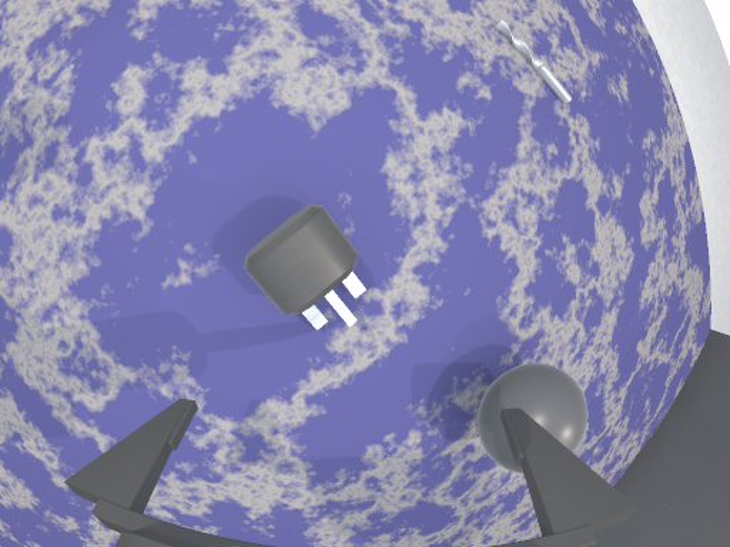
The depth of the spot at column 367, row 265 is 16.2cm.
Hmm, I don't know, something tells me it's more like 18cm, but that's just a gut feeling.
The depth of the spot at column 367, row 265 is 16.2cm.
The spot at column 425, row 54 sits 15cm from the camera.
